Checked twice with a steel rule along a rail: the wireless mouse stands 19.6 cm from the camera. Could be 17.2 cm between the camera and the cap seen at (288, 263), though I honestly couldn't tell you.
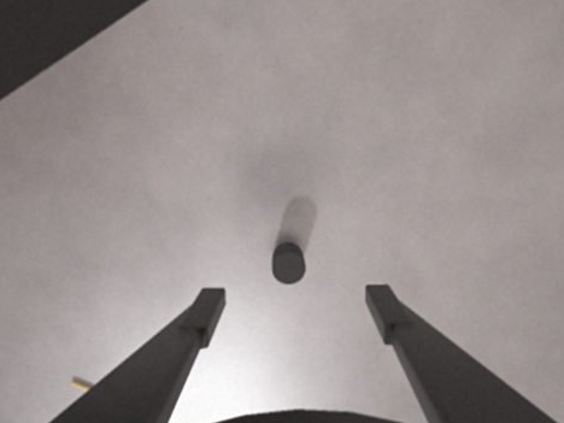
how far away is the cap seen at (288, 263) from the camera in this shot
22.7 cm
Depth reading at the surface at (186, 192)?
23.7 cm
